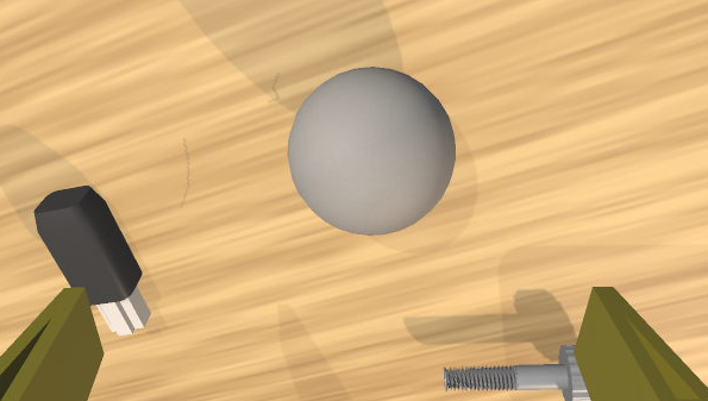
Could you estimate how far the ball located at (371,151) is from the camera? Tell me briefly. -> Roughly 128 mm.
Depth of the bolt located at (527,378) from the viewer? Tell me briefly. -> Roughly 199 mm from the viewpoint.
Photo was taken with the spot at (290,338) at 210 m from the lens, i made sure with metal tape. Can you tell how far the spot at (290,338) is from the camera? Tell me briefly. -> About 213 mm, going by the photo. Is 210 m a typo?
